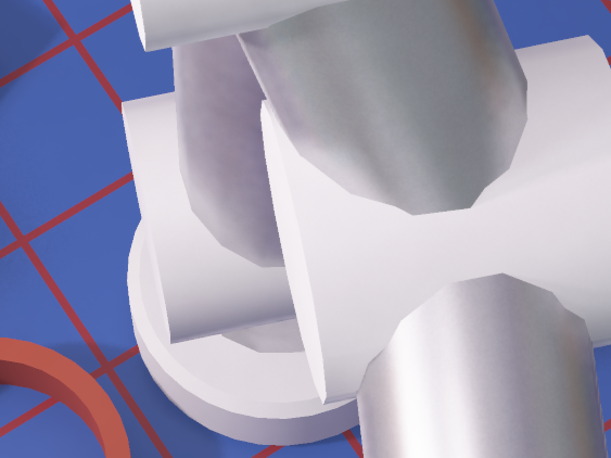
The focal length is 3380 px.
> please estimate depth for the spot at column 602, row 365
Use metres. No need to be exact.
1.1m
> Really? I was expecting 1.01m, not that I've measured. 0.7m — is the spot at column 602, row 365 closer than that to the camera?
nope
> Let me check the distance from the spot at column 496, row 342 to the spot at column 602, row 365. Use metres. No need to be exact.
0.33m
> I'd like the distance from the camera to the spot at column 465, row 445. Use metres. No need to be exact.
0.77m
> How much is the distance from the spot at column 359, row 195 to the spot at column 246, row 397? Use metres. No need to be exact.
0.3m
